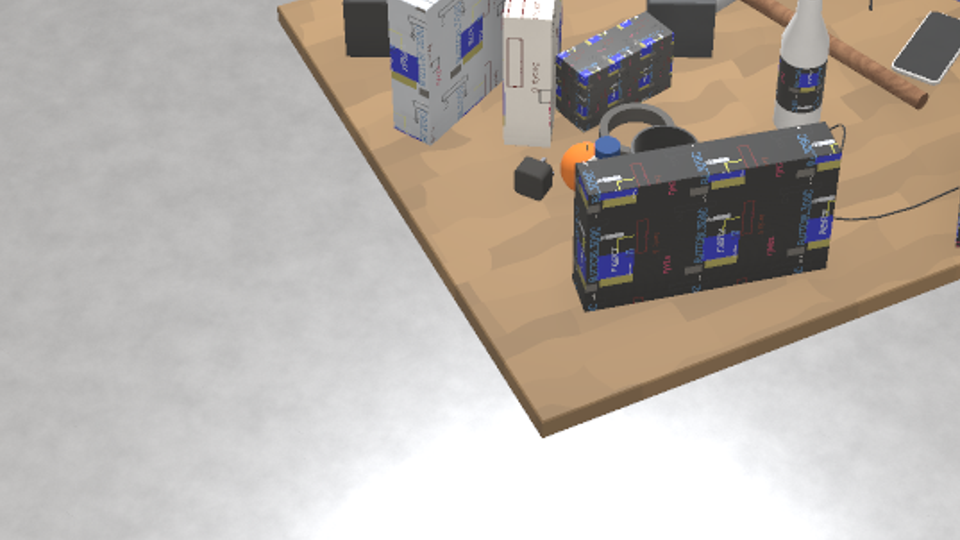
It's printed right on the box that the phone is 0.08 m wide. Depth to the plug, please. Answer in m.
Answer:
About 3.06 m
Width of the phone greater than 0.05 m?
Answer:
Yes
